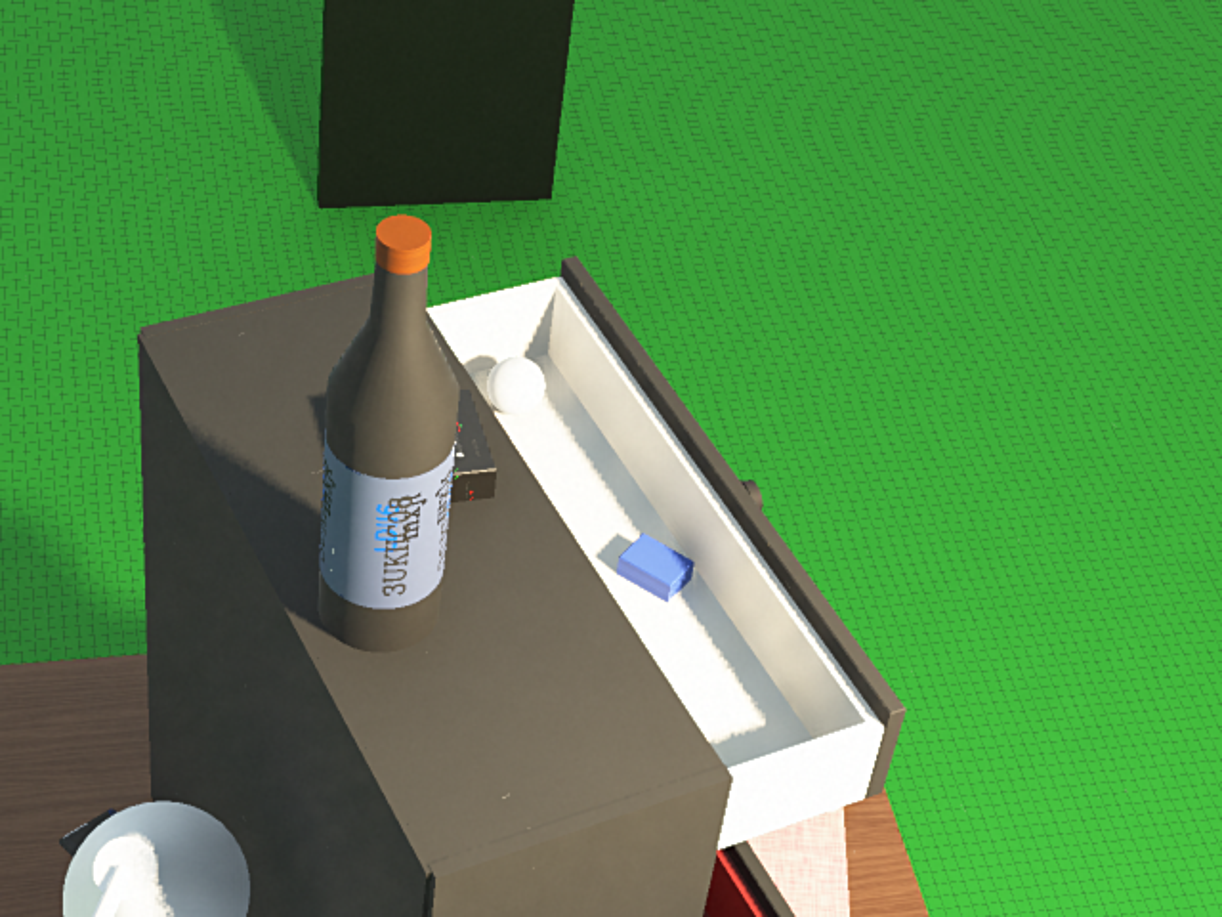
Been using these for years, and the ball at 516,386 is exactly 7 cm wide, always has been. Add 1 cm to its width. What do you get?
8 cm
